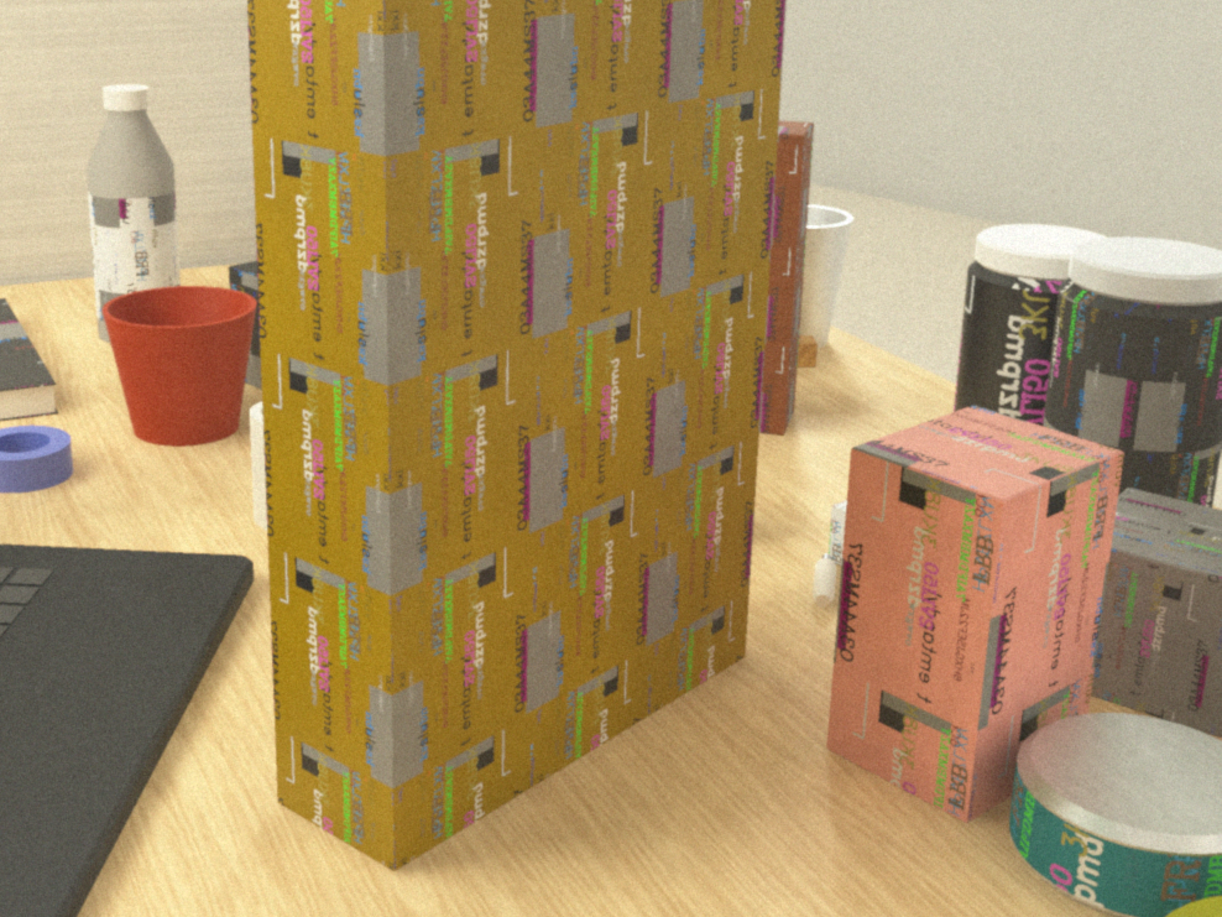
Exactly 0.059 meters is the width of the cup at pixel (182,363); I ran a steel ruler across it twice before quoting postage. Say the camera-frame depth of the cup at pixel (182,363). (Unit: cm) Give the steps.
Real span = 5.9 cm (as stated)
Edges: (116, 366), (246, 366)
Span in the image = 246 - 116 = 130 px
Focal length ≈ 1640 px
Depth = focal length × real span / span in the image = 1640 × 5.9 / 130 = 74.4 cm
